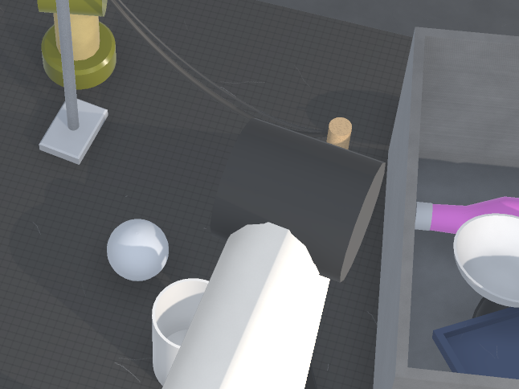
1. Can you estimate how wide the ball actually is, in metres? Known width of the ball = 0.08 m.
0.08
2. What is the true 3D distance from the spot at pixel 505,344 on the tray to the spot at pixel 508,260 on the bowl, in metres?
0.13
